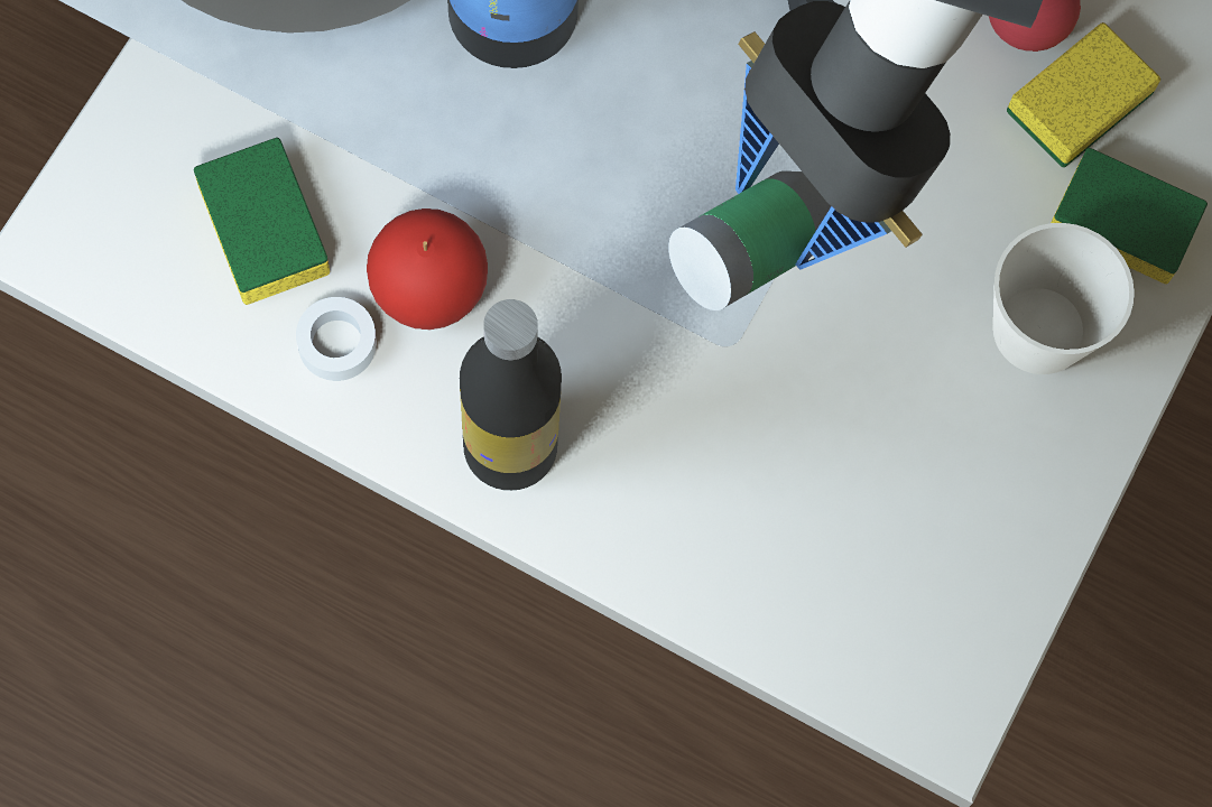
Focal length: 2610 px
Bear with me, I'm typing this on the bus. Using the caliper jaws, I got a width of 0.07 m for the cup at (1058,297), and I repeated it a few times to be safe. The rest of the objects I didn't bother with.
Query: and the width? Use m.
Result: 0.07 m
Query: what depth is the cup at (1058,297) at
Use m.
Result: 1.3 m
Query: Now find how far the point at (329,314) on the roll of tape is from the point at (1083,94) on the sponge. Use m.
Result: 0.4 m
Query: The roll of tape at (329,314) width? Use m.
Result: 0.04 m
